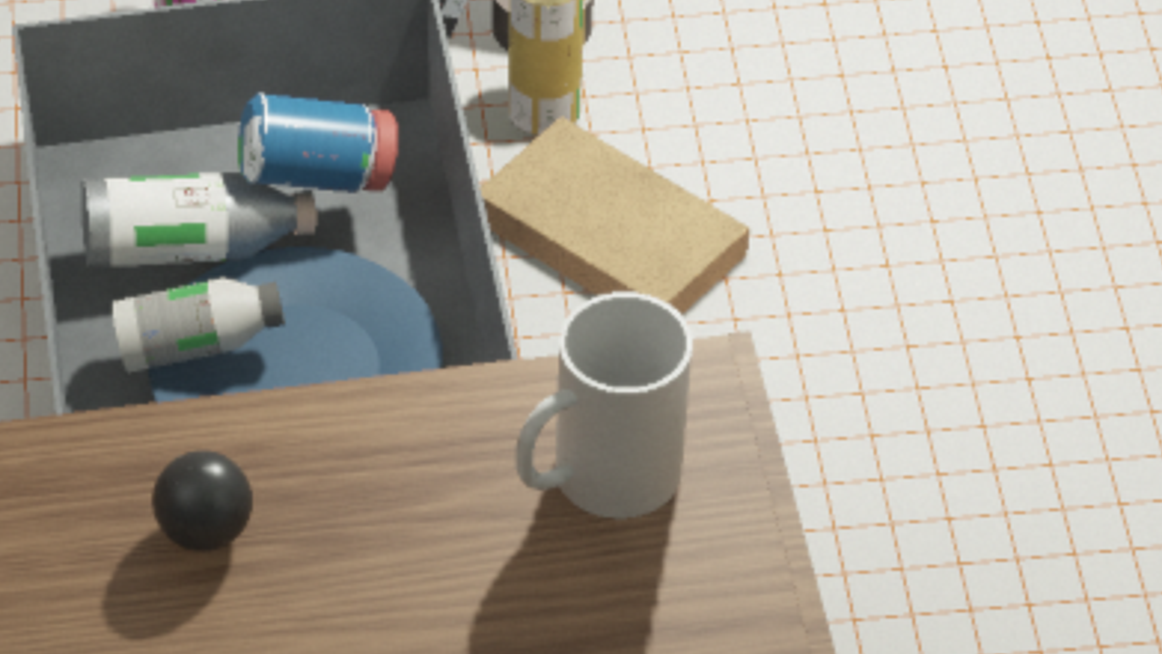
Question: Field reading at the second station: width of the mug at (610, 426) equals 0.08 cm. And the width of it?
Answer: About 0.08 m, going by the photo. Is 0.08 cm a typo?

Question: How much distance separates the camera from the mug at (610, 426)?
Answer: 1.79 m

